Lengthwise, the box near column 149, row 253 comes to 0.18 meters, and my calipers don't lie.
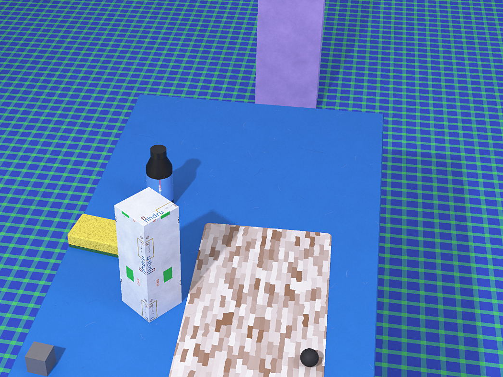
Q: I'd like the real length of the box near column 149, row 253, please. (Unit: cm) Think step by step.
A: Actual span ≈ 18.0 cm (given)
There's nothing to calculate: the length is 18.0 cm.
